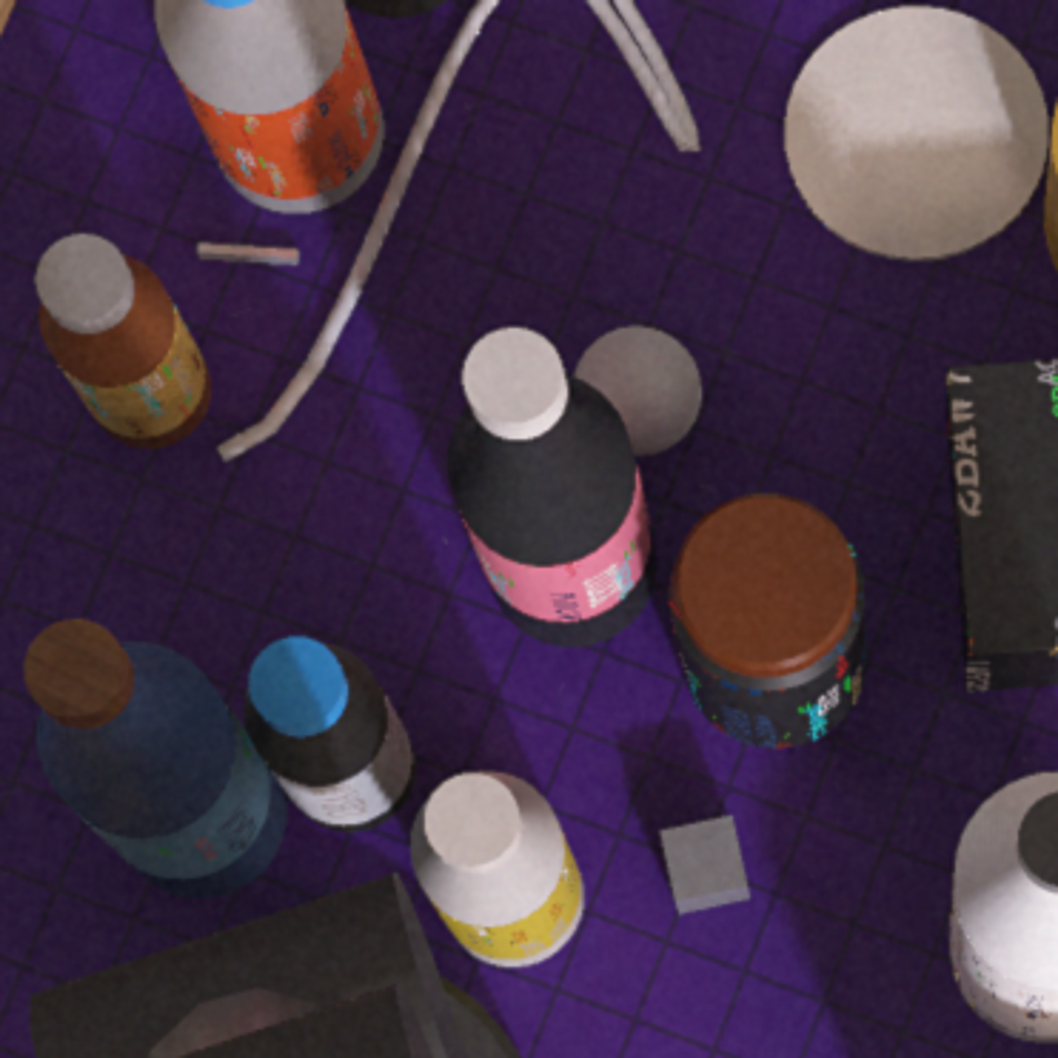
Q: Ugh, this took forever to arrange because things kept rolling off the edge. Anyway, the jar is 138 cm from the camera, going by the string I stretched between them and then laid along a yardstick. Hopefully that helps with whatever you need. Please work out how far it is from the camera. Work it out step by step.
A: Distance from the camera = 138.0 cm (given)
So the depth is 138.0 cm.
